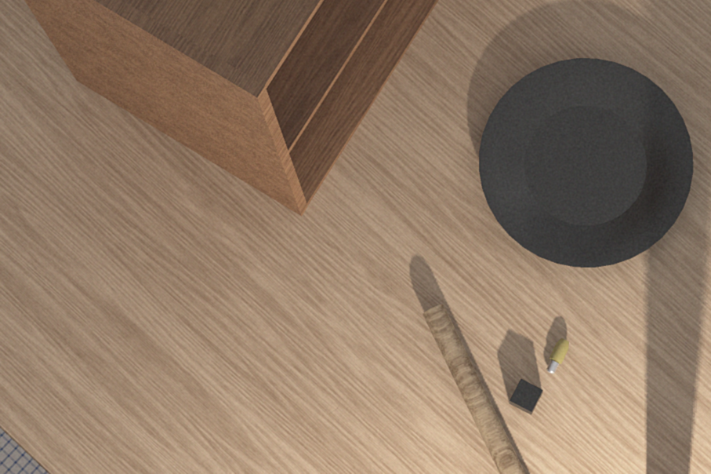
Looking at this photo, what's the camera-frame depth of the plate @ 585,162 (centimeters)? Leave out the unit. 268
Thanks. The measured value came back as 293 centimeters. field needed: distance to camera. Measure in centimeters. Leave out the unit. 293
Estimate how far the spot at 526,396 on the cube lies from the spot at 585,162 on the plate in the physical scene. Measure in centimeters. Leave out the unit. 30
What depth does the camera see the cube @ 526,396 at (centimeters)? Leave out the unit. 284
